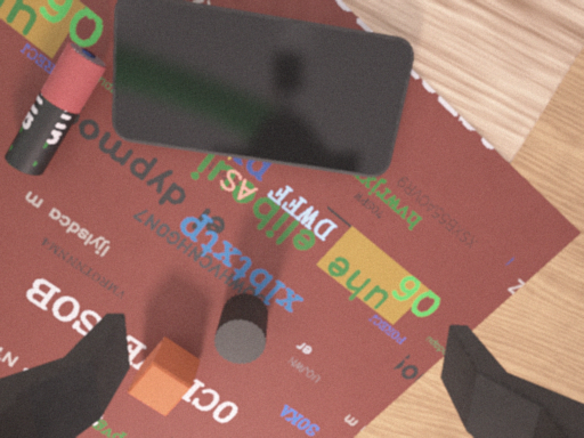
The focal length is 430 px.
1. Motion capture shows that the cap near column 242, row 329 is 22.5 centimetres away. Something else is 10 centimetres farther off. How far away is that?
Going by the figure you gave, it's 32.5 centimetres.
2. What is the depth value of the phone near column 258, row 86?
The camera is 20.7 centimetres from the phone near column 258, row 86.
